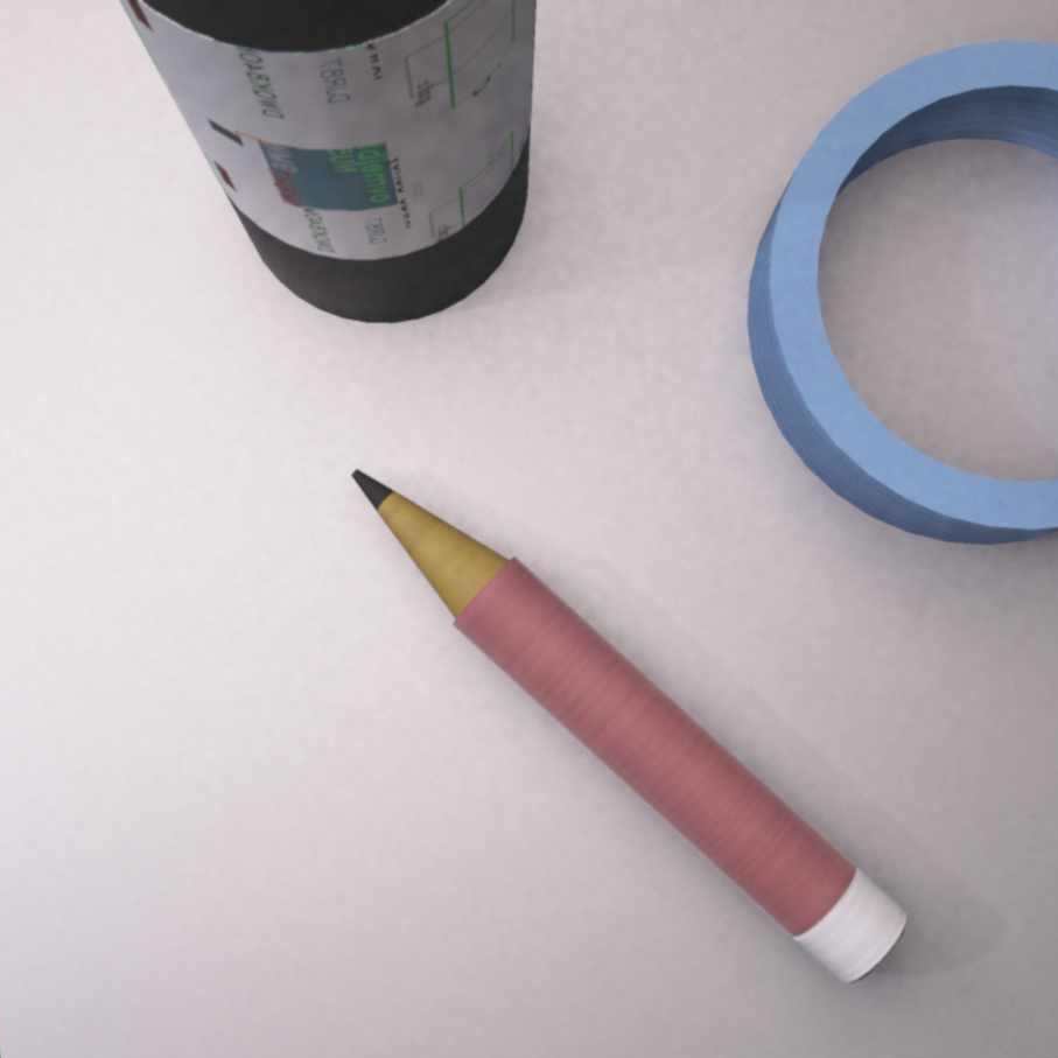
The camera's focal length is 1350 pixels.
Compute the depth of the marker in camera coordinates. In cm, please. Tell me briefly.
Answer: About 25.1 centimeters from the camera.
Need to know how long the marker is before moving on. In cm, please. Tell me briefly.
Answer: 13.5 centimeters.
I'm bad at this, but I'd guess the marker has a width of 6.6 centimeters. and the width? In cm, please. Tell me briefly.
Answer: Something like 1.8 centimeters.
